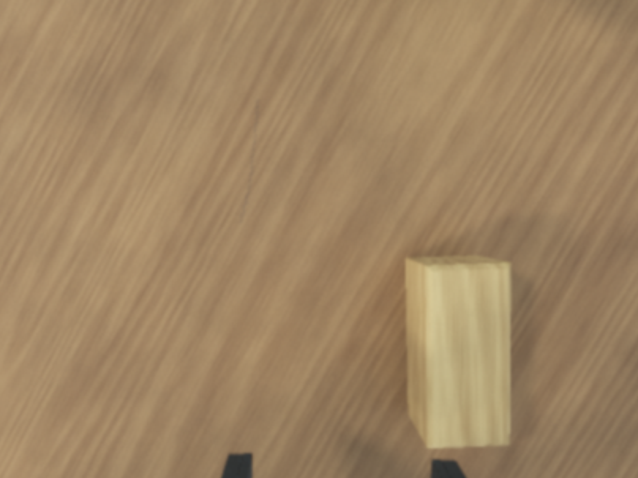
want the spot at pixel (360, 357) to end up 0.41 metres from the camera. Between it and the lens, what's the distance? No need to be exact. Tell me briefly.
It's 0.15 metres away.
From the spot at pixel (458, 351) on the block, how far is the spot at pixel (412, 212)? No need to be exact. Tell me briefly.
Around 0.05 metres.
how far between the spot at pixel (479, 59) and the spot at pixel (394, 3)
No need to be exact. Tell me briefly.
0.03 metres or so.
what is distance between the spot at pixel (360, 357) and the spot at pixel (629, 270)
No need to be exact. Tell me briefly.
It comes to 0.09 metres.
